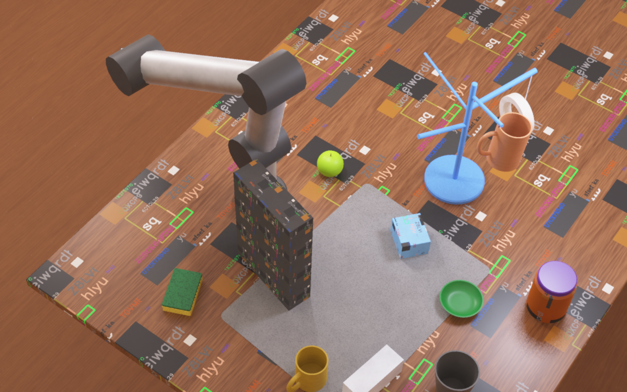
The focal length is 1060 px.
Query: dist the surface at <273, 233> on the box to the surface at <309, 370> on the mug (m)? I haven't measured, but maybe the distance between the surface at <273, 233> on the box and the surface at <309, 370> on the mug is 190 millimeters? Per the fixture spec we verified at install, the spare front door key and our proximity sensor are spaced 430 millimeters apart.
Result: About 0.31 meters
